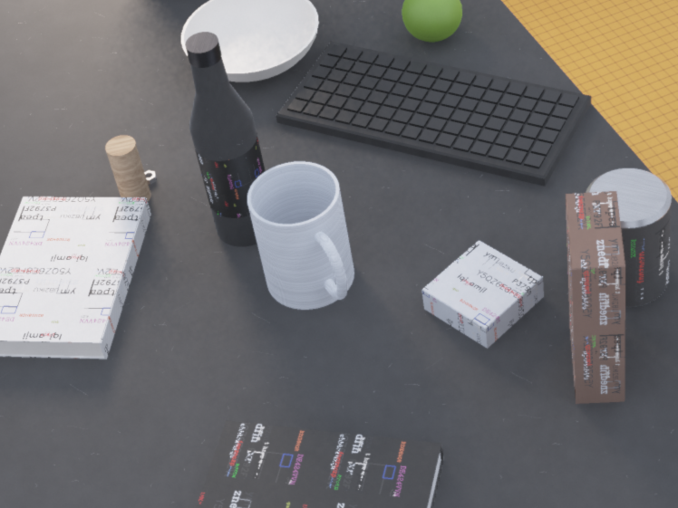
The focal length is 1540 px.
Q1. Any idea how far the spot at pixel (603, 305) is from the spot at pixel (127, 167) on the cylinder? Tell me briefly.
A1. About 53 centimetres, straight-line.

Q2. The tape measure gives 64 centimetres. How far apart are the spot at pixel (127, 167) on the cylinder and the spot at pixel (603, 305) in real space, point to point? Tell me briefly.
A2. 64 centimetres, as you mentioned.

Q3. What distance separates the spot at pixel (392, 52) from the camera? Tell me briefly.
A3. 203 centimetres from the camera.

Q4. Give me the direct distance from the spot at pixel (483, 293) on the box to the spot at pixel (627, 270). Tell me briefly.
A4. 16 centimetres

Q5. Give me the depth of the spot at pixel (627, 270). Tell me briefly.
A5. The camera is 163 centimetres from the spot at pixel (627, 270).

